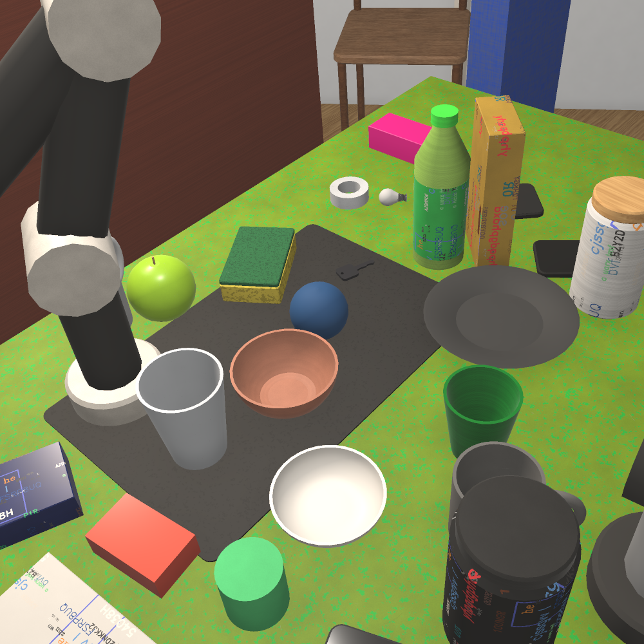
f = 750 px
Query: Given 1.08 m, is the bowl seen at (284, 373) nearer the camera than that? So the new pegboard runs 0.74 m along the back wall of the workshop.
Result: yes
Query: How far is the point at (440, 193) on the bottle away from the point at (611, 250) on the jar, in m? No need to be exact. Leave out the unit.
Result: 0.2
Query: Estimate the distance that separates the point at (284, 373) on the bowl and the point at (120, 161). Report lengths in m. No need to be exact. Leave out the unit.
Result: 0.63
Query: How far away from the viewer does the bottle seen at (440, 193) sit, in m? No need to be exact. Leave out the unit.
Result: 0.86
